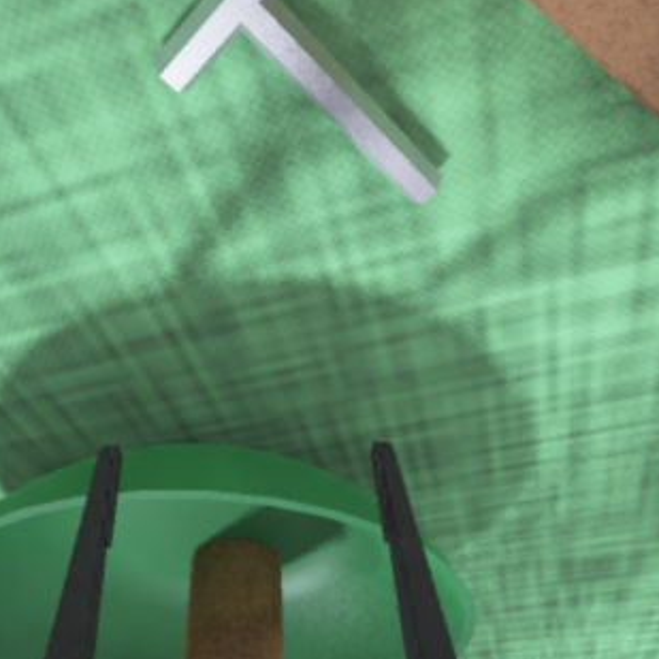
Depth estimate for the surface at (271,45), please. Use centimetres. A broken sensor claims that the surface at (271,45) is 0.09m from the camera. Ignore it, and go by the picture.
10.8cm
